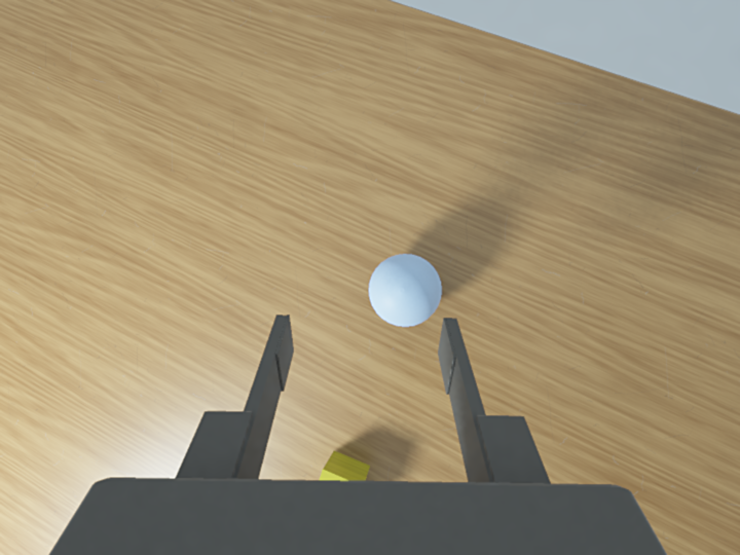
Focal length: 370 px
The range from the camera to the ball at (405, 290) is 0.186 m.
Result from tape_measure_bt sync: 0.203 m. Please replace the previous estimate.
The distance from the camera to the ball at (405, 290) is 0.203 m.
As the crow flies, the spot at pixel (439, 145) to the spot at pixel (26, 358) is 0.355 m.
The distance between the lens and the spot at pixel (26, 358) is 0.294 m.
